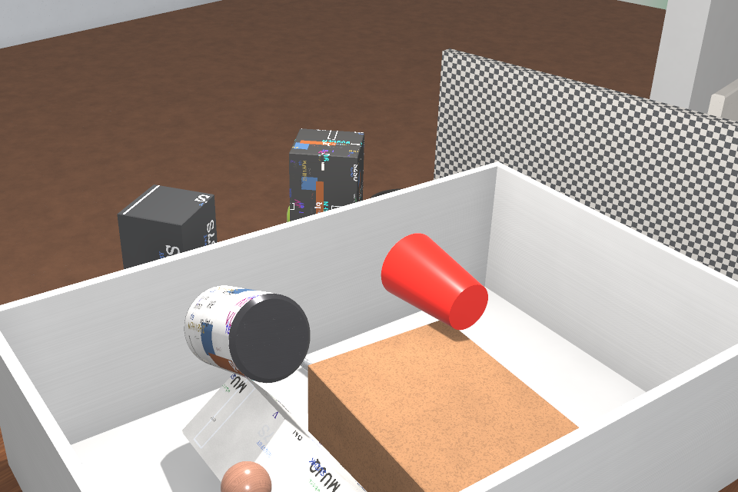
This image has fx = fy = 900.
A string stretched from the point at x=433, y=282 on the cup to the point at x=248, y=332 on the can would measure 22 centimetres.
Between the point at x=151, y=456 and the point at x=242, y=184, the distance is 219 centimetres.
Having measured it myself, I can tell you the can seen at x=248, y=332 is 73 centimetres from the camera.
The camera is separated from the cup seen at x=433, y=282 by 88 centimetres.
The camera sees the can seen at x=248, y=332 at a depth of 73 centimetres.
